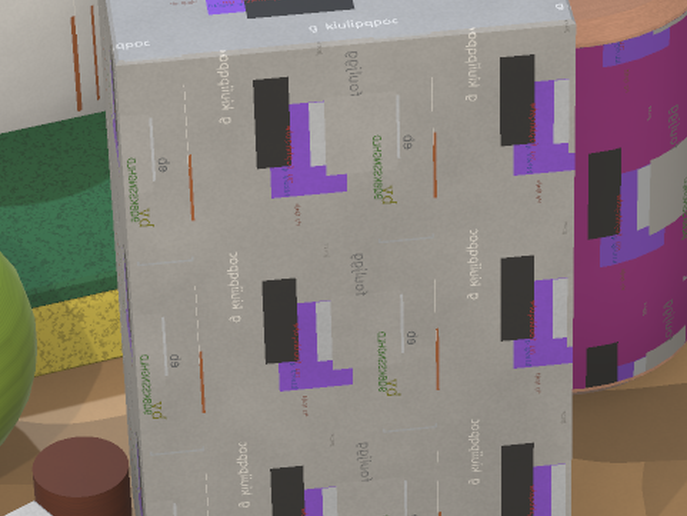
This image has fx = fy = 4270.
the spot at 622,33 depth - 0.99 metres
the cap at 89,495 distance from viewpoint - 0.98 metres
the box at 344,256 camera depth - 0.91 metres
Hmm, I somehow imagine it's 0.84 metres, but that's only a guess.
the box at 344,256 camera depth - 0.91 metres
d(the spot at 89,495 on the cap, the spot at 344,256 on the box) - 0.1 metres
